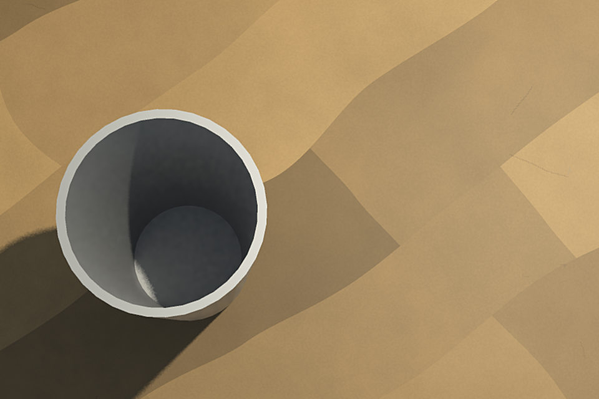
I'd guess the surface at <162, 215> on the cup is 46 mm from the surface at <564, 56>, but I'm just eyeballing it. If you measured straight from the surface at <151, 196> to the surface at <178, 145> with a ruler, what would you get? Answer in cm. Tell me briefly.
approx 5.5 cm
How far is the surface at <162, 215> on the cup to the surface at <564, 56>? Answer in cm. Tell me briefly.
That's roughly 17.3 cm.
